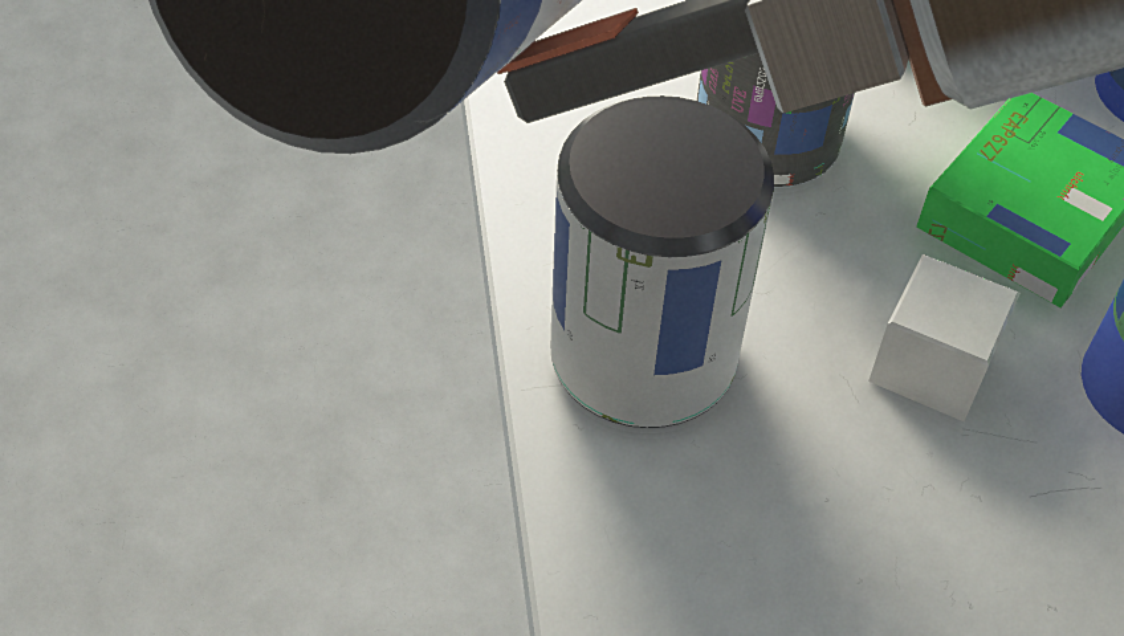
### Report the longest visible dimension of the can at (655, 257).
12.5 centimetres.

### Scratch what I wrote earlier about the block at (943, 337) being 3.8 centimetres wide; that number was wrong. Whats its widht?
3.9 centimetres.

